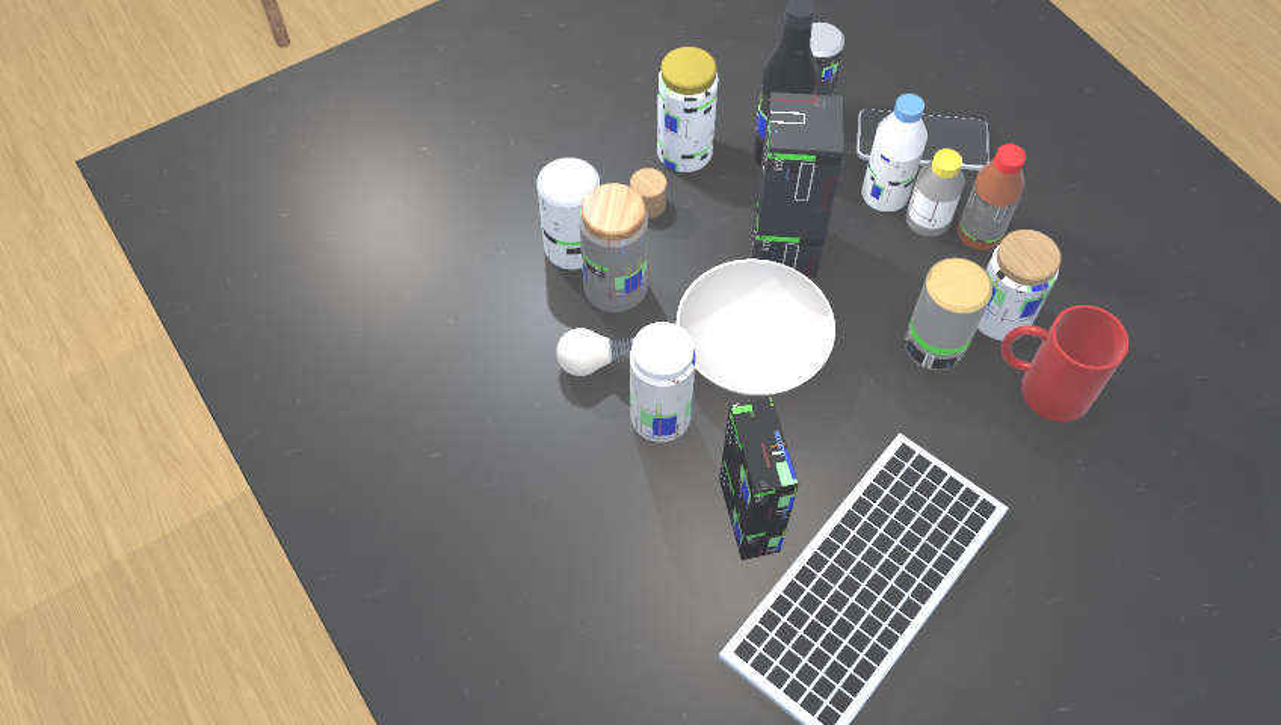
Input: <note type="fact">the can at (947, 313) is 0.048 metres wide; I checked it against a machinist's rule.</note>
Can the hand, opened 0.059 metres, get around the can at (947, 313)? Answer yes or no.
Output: Yes
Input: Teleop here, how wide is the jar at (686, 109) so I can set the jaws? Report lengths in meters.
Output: Approx. 0.048 metres
